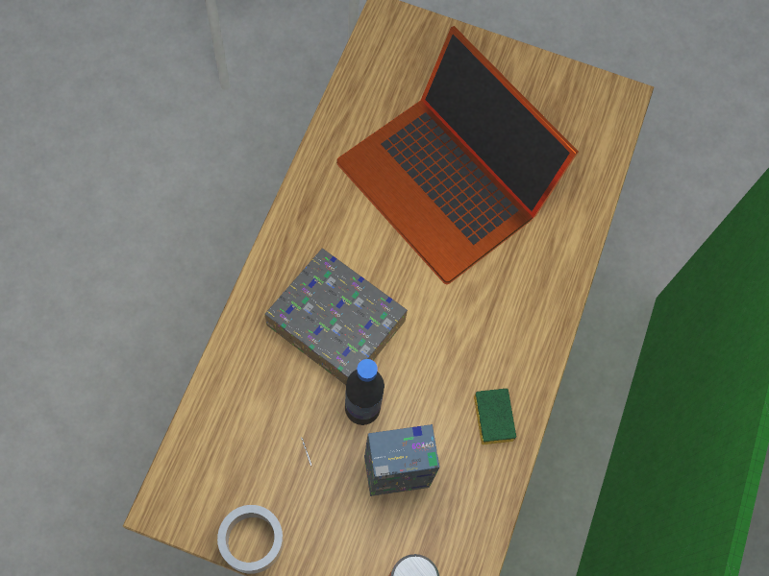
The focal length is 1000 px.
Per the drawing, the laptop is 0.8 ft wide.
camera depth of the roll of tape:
3.9 ft
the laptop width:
0.8 ft
